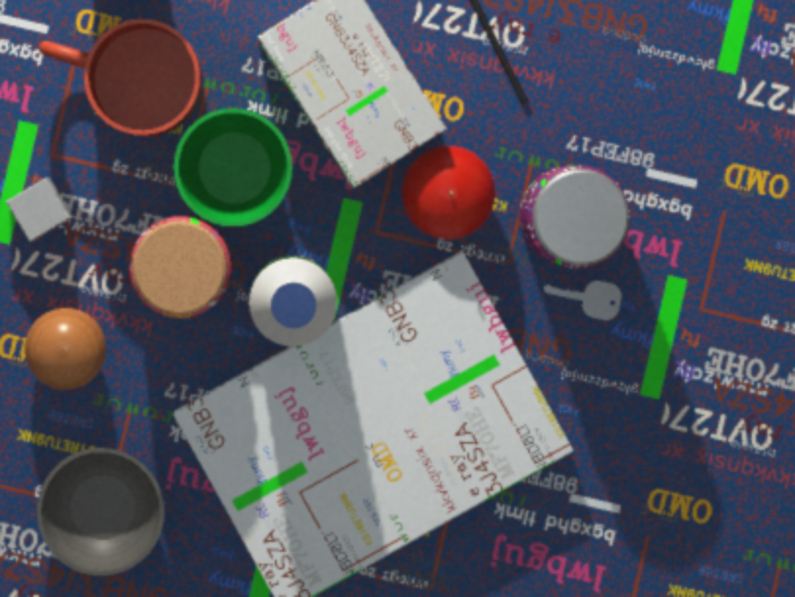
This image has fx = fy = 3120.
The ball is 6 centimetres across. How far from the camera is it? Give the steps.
Actual size ≈ 6.0 cm (from the question)
Edges: (26, 349), (105, 349)
Apparent size = 105 − 26 = 79 px
Distance from the camera = focal length × actual size / apparent size = 3120 × 6.0 / 79 = 237.0 cm
